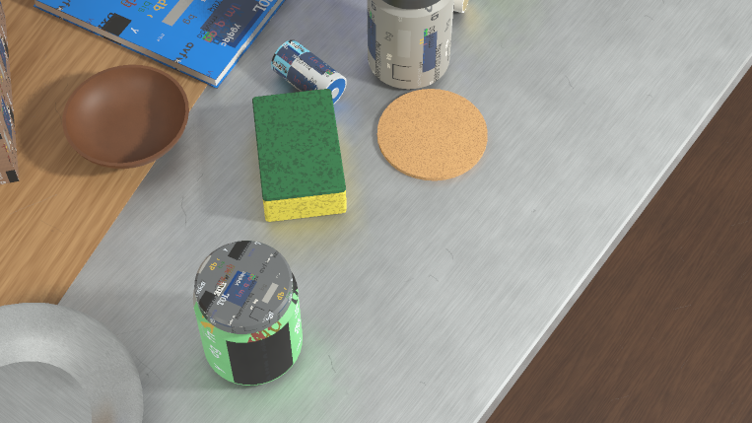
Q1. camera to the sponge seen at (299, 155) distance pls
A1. 106.7 cm

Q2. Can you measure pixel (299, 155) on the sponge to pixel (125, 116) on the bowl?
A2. 16.9 cm

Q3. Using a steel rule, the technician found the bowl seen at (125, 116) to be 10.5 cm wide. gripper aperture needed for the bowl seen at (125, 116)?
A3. 10.5 cm

